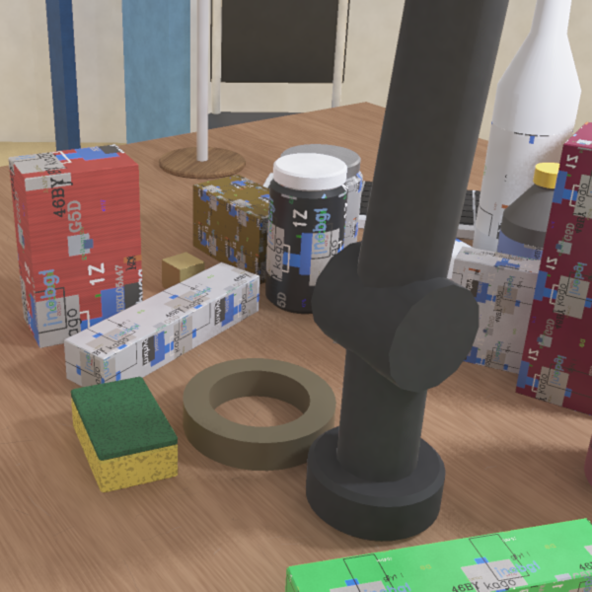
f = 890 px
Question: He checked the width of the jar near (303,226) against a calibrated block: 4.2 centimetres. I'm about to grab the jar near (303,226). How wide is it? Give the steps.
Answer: Real size ≈ 4.2 cm (given)
Answer: 4.2 cm
